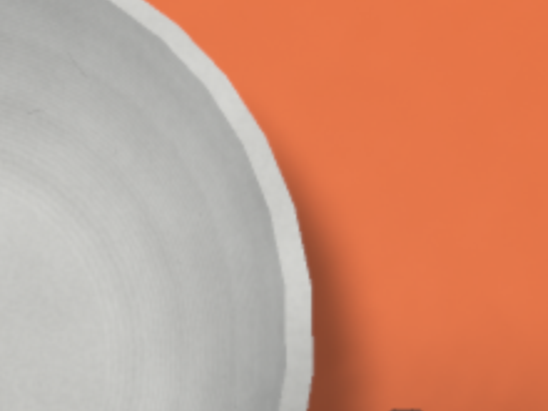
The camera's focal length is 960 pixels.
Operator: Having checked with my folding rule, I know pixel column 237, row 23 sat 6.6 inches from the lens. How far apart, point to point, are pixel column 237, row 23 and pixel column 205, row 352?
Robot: Straight line: 2.5 inches.
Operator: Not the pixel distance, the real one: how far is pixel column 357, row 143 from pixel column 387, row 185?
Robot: It comes to 0.3 inches.
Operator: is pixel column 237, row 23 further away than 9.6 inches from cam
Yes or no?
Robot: No.
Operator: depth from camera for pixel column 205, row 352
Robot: 5.1 inches.
